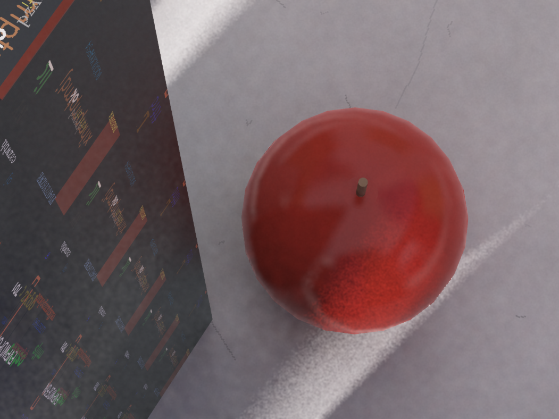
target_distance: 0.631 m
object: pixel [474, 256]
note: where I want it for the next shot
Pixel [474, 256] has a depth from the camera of 0.442 m.
